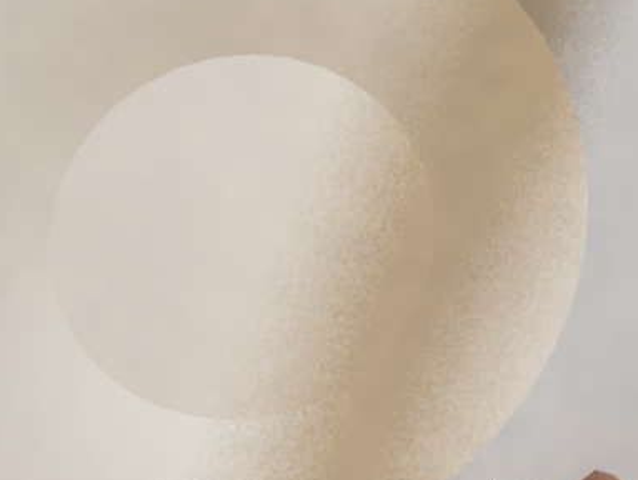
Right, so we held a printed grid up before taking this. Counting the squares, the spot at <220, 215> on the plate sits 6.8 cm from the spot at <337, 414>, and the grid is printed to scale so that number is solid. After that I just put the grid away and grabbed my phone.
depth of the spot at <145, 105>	18.7 cm
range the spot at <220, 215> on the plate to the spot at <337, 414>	6.8 cm
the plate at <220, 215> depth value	20 cm
